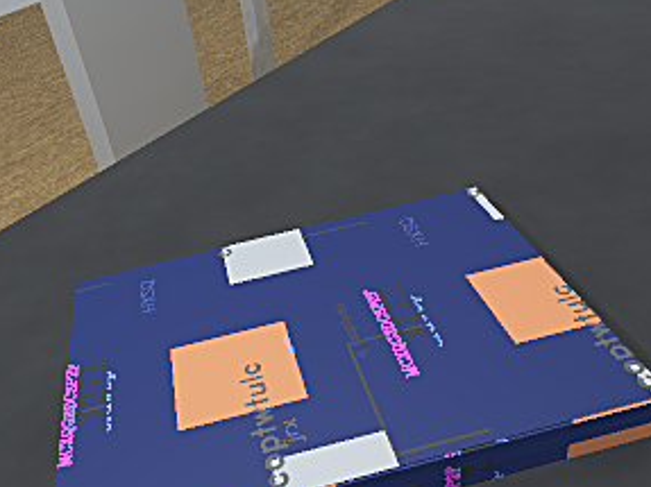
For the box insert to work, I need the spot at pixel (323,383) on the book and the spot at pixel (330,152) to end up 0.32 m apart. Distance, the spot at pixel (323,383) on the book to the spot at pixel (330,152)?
0.25 m
